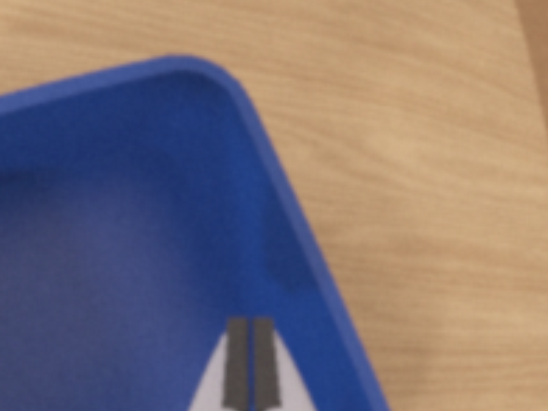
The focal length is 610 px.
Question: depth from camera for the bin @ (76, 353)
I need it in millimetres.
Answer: The bin @ (76, 353) sits about 178 millimeters away.

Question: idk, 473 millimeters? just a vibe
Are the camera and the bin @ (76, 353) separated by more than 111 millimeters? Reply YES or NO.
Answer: YES

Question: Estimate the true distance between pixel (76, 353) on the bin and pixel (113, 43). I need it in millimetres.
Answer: About 116 millimeters.

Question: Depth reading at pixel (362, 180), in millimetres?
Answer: It's about 252 millimeters away.

